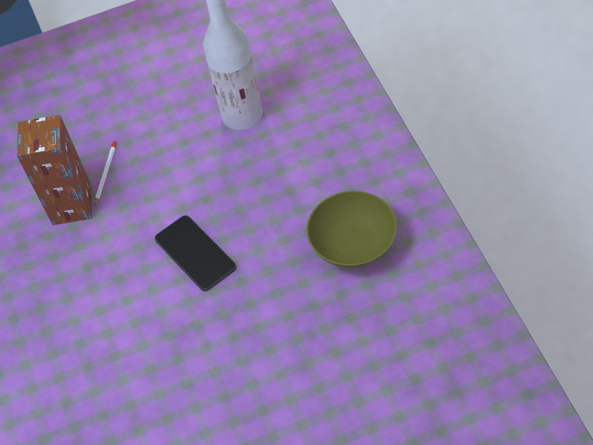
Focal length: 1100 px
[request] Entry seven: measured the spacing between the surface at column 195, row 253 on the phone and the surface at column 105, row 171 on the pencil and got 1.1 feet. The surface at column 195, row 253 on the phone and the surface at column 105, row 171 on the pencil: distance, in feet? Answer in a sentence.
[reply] I'll go with the given 1.1 feet.
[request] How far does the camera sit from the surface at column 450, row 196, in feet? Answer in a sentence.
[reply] The camera is 12.7 feet from the surface at column 450, row 196.
